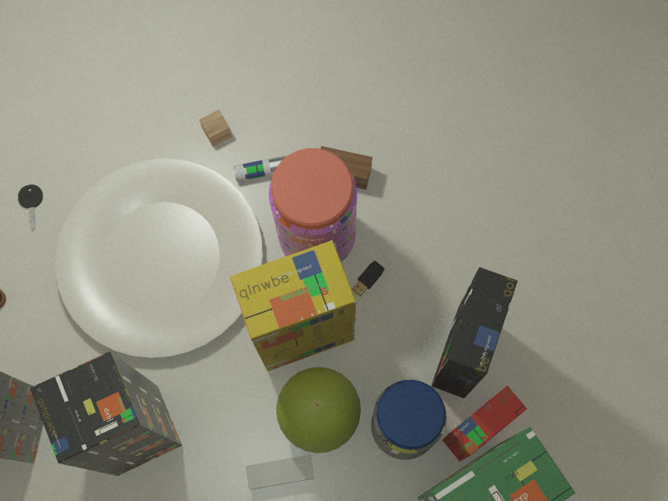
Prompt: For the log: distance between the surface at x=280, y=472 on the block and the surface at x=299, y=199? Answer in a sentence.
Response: The vector from the surface at x=280, y=472 on the block to the surface at x=299, y=199 has a length of 27.7 centimeters.

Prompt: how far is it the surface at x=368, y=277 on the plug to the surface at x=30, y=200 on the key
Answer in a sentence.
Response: From the surface at x=368, y=277 on the plug to the surface at x=30, y=200 on the key it is 38.3 centimeters.

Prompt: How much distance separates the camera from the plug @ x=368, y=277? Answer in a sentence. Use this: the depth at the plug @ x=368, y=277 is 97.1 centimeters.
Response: The camera is separated from the plug @ x=368, y=277 by 97.1 centimeters.

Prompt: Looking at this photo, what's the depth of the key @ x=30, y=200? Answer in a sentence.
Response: Along the camera's viewing axis, the key @ x=30, y=200 is 100.8 centimeters out.

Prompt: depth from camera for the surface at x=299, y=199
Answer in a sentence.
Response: The surface at x=299, y=199 sits 84.7 centimeters from the camera.

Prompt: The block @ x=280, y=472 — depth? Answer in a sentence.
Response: The distance between the lens and the block @ x=280, y=472 is 91.1 centimeters.

